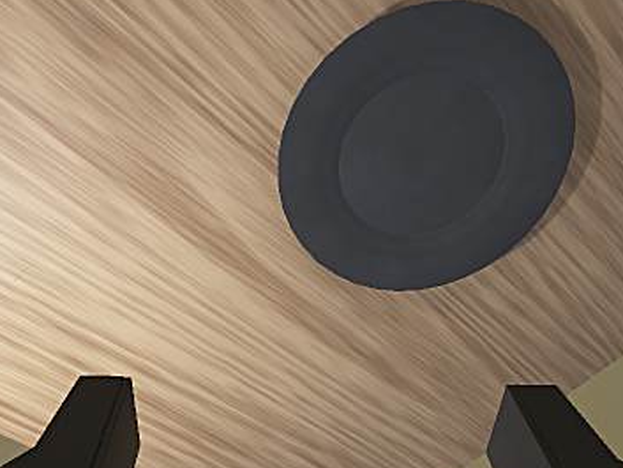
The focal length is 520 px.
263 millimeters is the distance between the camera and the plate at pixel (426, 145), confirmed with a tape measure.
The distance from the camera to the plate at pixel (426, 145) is 263 millimeters.
